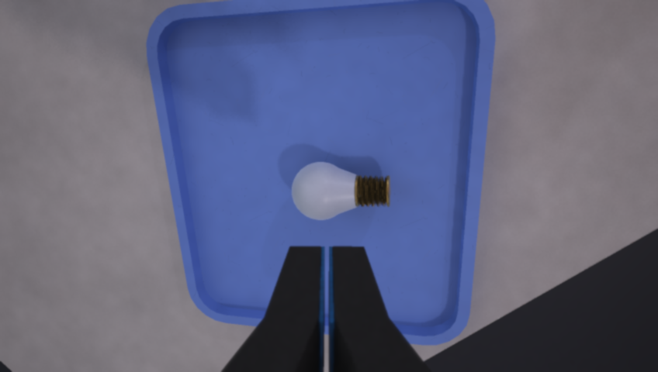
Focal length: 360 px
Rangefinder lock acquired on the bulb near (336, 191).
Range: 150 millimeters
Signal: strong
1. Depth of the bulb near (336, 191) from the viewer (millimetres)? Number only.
150
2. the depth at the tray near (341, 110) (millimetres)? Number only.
162
